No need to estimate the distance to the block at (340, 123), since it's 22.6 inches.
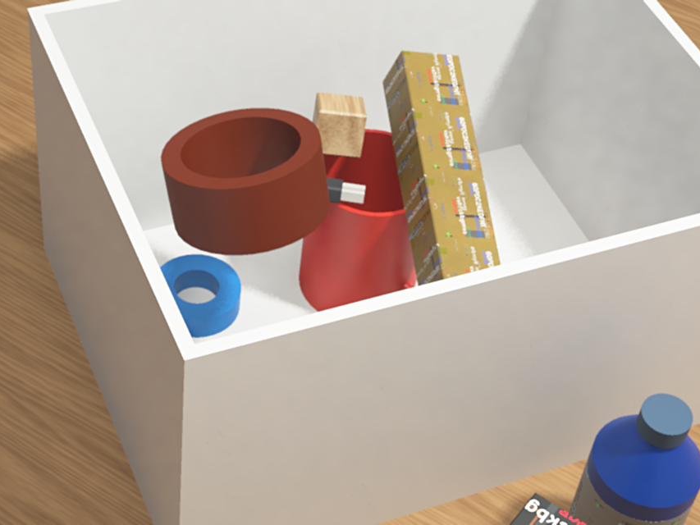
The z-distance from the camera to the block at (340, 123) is 22.6 inches.
